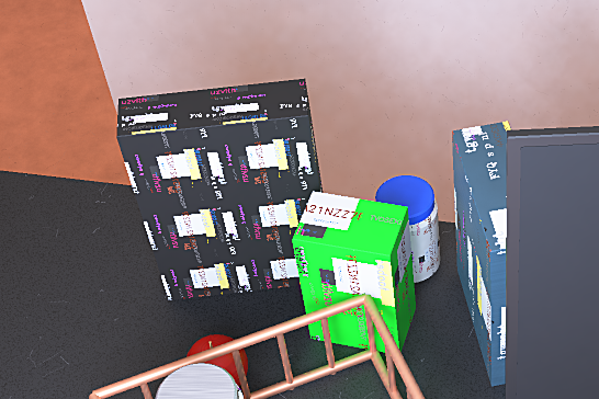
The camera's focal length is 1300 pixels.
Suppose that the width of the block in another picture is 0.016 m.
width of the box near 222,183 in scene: 0.18 m.
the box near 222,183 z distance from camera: 1.28 m.
